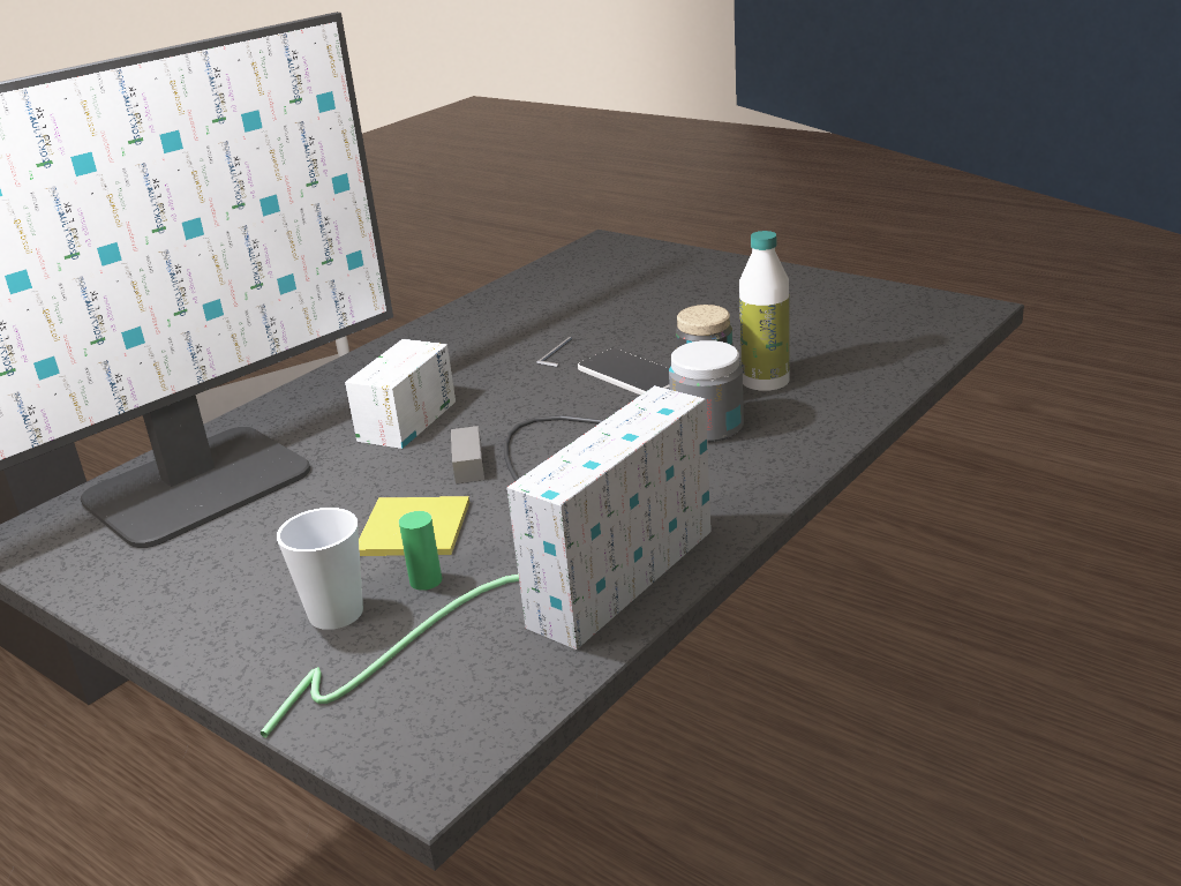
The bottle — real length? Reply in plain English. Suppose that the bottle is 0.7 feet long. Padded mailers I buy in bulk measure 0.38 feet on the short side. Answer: 0.7 feet, going by the figure you gave.
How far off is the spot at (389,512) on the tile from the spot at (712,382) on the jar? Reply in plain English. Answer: 1.4 feet
